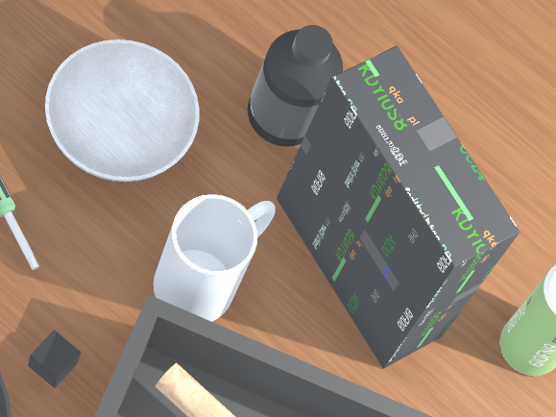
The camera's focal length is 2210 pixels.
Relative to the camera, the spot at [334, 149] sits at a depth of 1.66 m.
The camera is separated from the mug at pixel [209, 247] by 1.77 m.
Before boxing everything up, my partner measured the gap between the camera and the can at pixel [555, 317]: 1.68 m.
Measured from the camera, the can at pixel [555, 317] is 1.68 m away.
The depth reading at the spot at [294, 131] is 1.81 m.
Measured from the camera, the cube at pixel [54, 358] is 1.7 m away.
